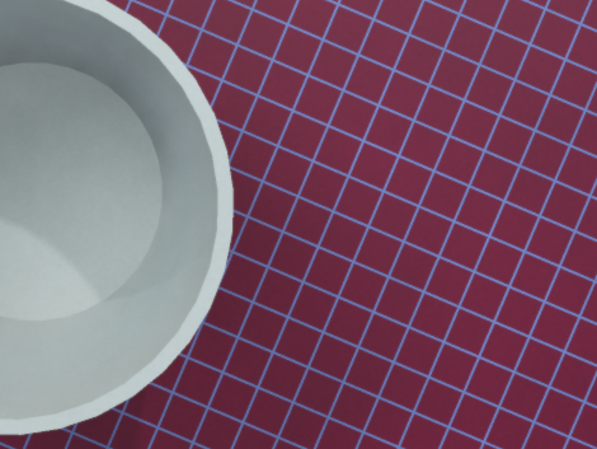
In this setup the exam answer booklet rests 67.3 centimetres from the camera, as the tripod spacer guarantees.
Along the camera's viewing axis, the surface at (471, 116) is 66.7 centimetres out.
